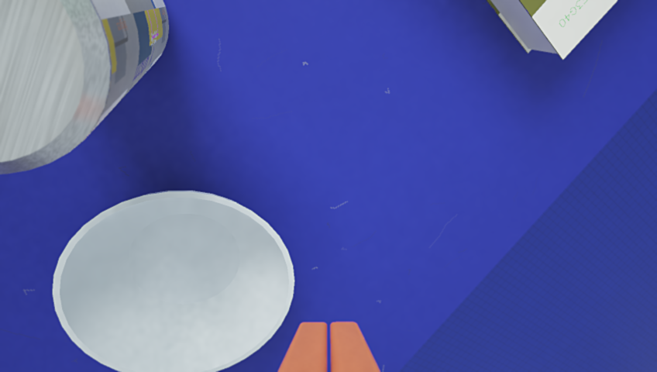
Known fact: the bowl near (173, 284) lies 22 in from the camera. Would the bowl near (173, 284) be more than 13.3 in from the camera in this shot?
yes
